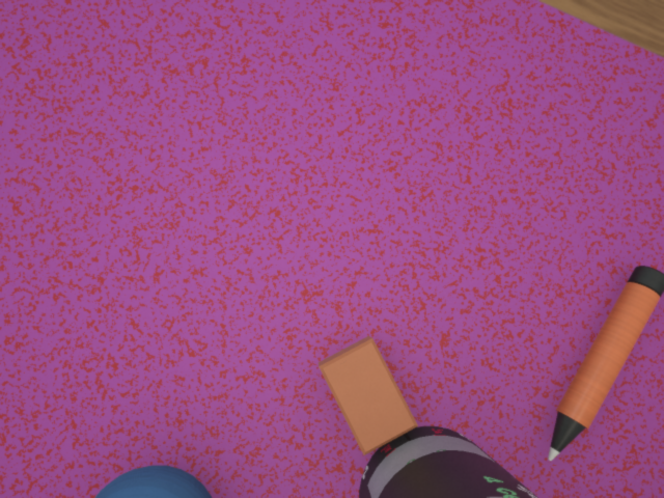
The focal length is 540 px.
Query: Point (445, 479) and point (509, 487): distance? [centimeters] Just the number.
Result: 2.1
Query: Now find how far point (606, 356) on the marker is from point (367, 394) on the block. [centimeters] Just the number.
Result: 11.3
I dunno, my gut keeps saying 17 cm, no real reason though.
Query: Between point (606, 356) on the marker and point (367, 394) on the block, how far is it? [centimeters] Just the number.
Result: 11.3
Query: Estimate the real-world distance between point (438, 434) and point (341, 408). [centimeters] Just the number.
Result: 4.4
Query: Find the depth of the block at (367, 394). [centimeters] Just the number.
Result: 24.1
